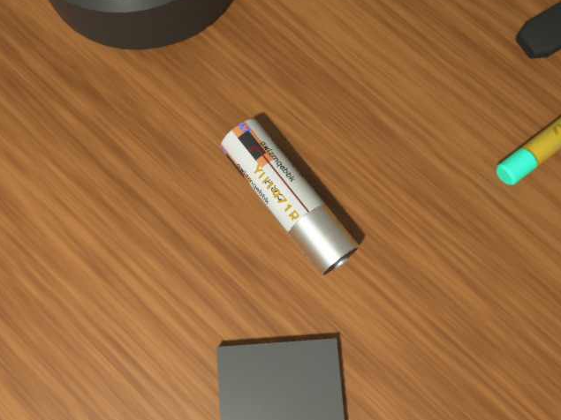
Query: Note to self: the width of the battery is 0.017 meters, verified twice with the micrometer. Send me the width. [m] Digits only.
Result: 0.017
